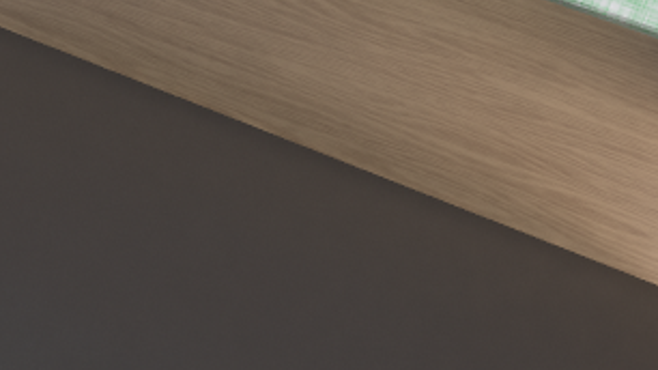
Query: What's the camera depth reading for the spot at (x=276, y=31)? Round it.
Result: 1.06 meters
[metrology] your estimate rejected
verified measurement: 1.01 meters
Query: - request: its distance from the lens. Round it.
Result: 1.01 meters
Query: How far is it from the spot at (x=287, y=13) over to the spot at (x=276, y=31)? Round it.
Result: 0.03 meters
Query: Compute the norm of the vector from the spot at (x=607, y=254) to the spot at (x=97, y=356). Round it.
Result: 0.79 meters
